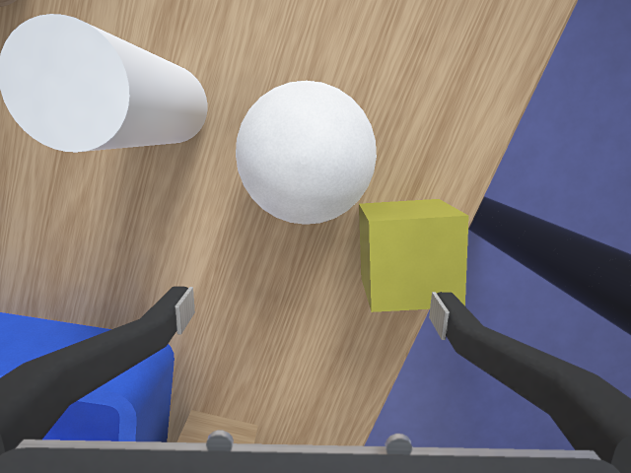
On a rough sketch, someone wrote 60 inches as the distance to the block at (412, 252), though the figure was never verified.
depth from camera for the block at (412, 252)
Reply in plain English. Along the camera's viewing axis, the block at (412, 252) is 6 inches out.
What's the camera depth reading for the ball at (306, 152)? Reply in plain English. Seen from the camera, the ball at (306, 152) lies at a depth of 5 inches.
